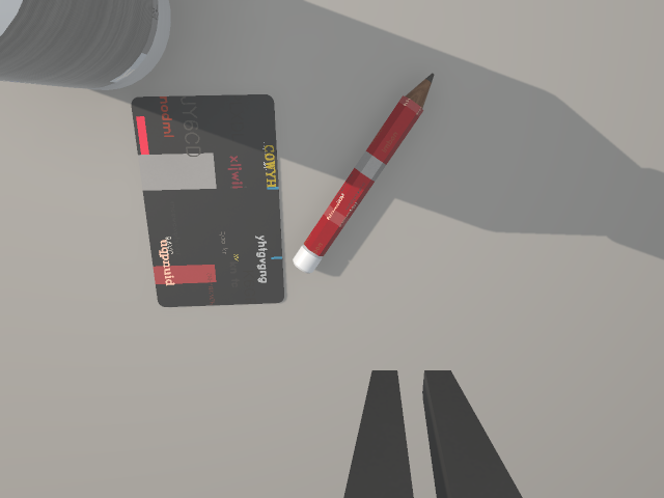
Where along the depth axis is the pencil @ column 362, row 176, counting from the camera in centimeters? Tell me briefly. I'd estimate 18.1 centimeters.
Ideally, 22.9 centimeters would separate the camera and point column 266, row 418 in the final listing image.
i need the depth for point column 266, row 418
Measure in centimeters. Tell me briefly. I'd say 22.1 centimeters.
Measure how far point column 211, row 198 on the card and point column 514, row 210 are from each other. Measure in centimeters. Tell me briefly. Close to 12.6 centimeters.
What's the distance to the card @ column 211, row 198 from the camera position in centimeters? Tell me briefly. About 19 centimeters.
